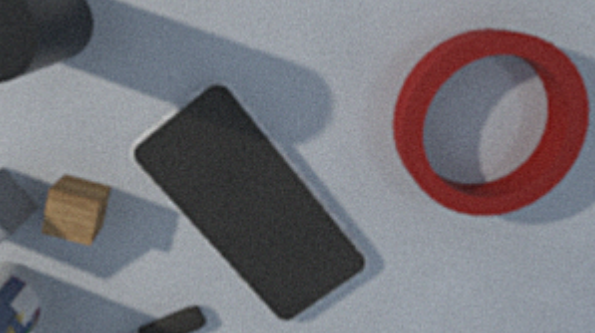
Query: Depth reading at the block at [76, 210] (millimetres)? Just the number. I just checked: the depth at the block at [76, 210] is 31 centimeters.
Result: 310
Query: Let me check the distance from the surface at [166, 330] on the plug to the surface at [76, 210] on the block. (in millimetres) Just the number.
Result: 95
